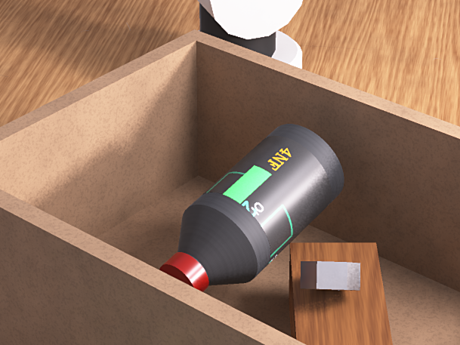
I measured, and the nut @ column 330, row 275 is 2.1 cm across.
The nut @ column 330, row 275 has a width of 2.1 cm.
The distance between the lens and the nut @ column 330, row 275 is 109.7 cm.
